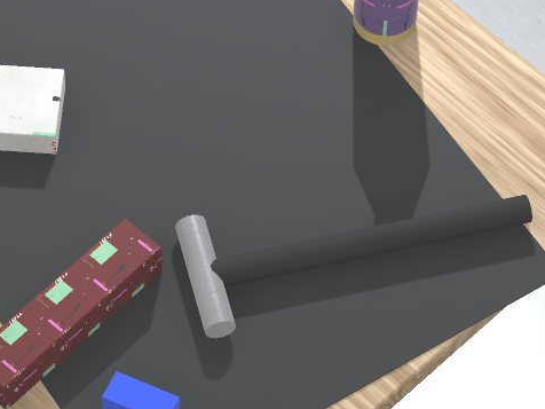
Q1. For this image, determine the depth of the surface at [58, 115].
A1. 8.4 feet

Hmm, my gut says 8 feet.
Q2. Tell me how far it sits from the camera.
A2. 8.4 feet

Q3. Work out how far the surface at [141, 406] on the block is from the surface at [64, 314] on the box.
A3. 0.4 feet

